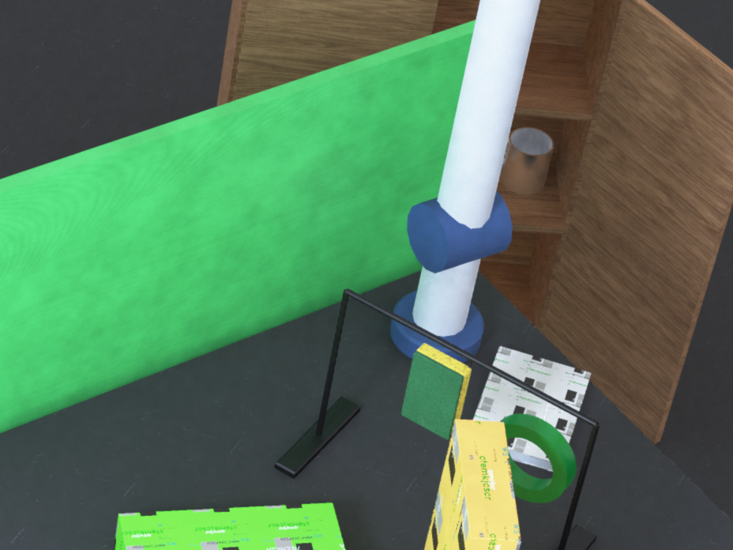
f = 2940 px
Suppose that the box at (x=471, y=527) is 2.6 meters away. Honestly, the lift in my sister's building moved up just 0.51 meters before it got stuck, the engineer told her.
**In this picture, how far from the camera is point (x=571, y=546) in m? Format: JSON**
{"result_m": 2.88}

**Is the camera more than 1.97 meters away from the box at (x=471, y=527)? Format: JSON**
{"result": true}

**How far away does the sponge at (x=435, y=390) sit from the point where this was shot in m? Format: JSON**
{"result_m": 2.8}

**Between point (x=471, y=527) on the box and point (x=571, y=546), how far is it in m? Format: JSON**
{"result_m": 0.31}

